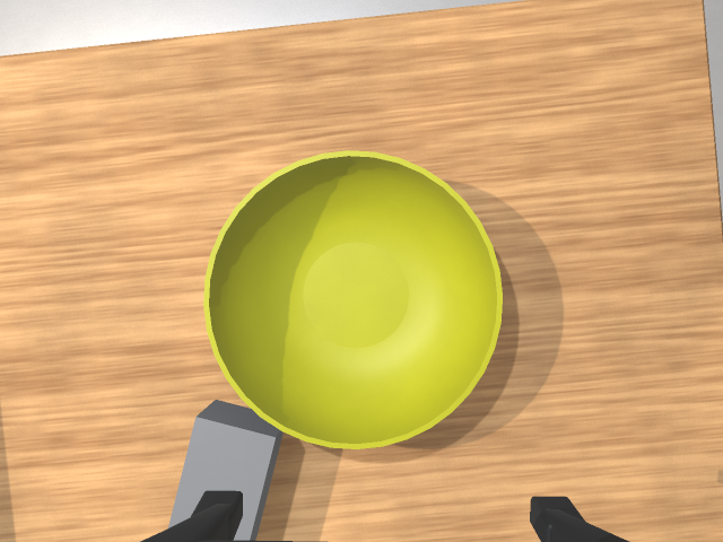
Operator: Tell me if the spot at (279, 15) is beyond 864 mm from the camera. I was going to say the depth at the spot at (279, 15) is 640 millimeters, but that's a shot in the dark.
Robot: Yes.
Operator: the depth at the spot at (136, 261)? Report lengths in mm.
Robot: 415 mm.
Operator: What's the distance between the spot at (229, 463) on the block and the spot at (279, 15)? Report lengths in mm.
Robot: 1114 mm.
